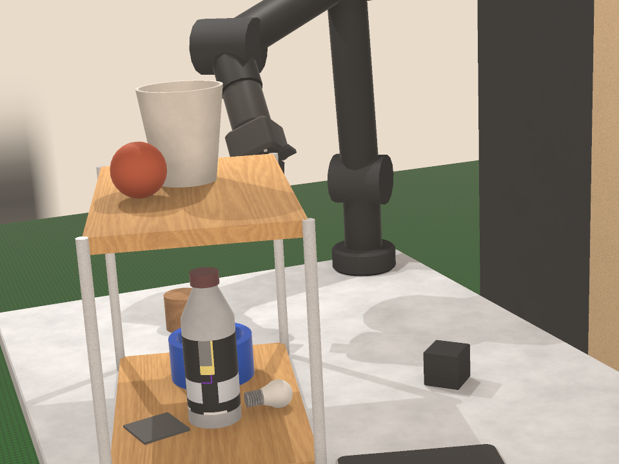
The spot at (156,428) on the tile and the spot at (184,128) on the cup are 12.1 in apart.
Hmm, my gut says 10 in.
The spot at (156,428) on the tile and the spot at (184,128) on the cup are 12.1 in apart.
